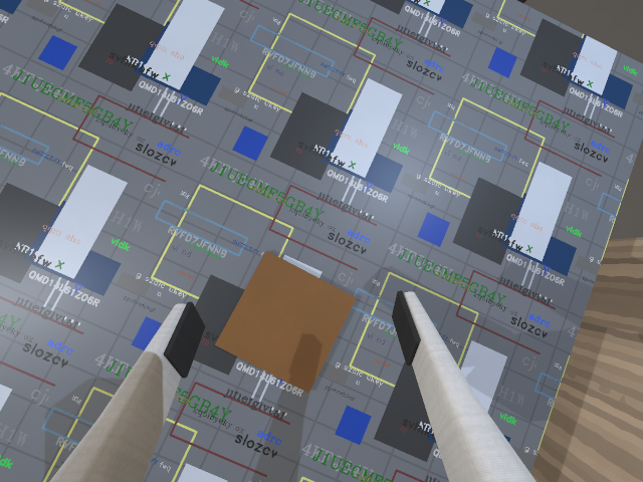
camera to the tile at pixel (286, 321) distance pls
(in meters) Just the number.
0.175

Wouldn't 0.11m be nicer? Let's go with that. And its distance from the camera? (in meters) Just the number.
0.175

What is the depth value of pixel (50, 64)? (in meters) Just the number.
0.181

